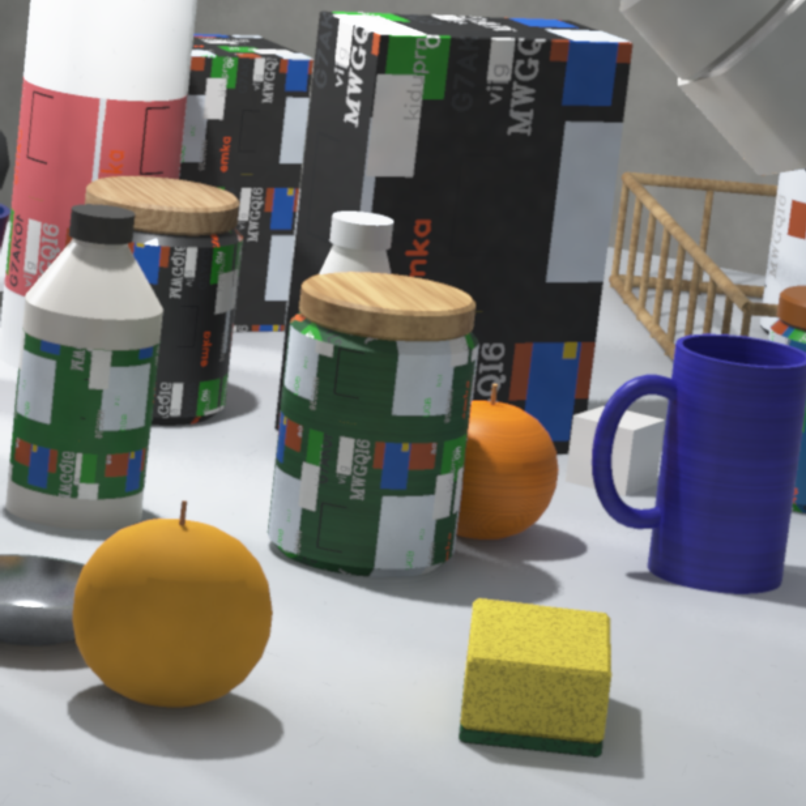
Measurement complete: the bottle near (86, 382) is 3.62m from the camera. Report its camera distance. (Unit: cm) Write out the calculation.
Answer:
Depth = 362.0 cm, as given
Answer: 362.0 cm
